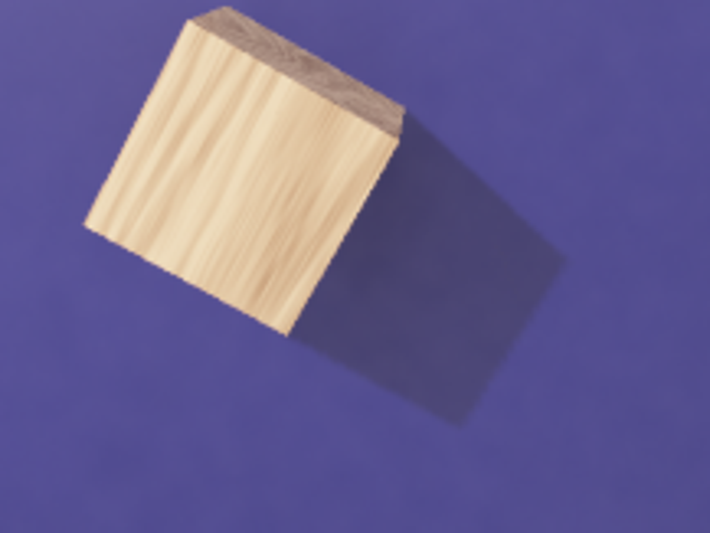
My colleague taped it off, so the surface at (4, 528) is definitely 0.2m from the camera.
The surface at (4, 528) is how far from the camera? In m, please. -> 0.2
